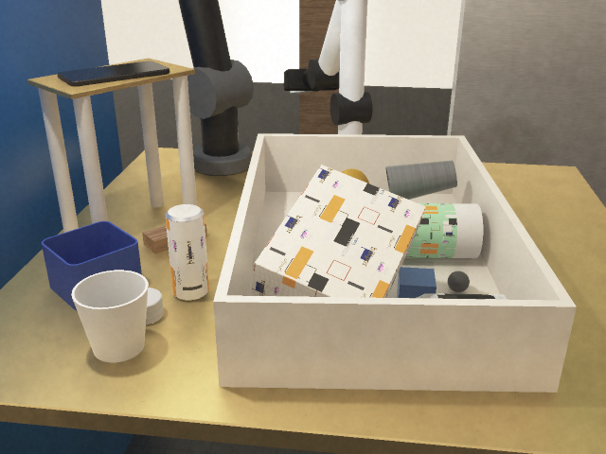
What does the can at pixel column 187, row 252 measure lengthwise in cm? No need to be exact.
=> 14 centimeters
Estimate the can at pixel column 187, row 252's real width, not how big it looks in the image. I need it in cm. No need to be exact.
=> 5 centimeters
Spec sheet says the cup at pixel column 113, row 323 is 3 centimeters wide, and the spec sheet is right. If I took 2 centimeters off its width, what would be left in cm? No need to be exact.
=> 1 centimeter
